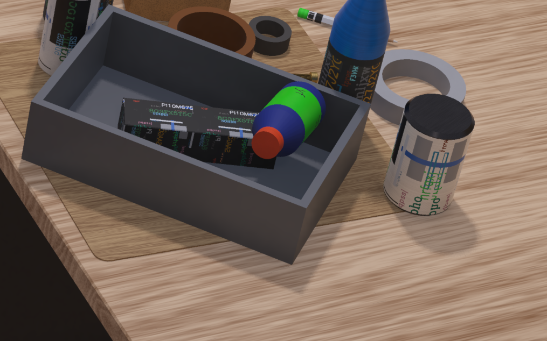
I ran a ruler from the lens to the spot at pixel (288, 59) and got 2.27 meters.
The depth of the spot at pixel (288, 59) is 2.27 meters.
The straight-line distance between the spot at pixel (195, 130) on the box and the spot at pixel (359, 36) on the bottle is 0.14 meters.
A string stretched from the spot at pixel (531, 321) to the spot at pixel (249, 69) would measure 0.29 meters.
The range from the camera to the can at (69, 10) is 2.15 meters.
